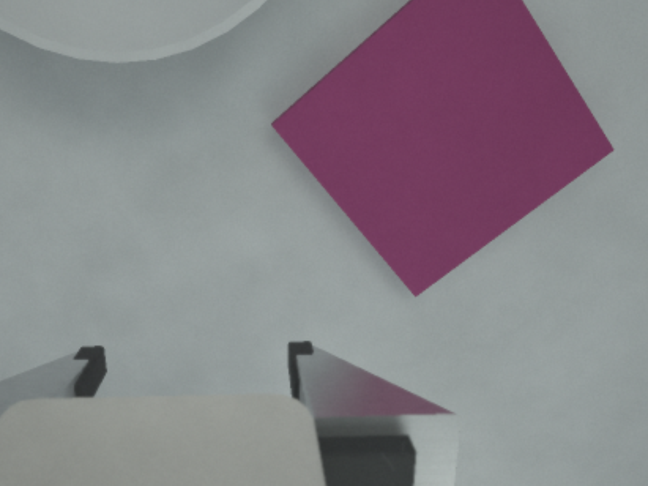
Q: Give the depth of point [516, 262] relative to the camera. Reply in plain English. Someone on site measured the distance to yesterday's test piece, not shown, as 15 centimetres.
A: The camera is 23.6 centimetres from point [516, 262].
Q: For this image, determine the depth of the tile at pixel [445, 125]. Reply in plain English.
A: It's roughly 20.3 centimetres from the lens.
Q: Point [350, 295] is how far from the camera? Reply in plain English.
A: Roughly 23 centimetres.
